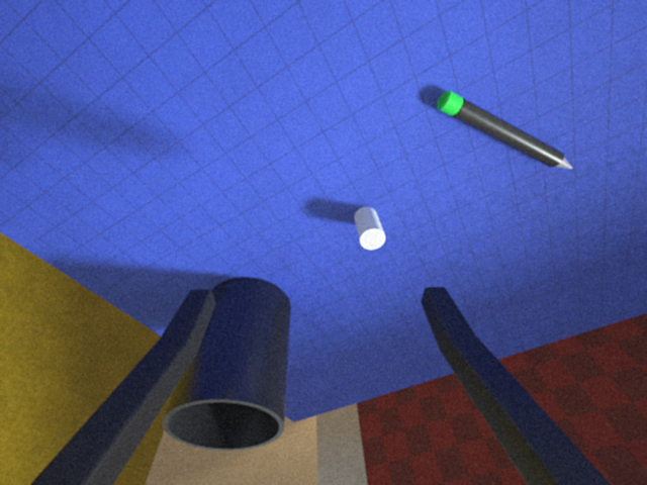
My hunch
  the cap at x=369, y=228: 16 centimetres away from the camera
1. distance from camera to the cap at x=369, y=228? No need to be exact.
18 centimetres
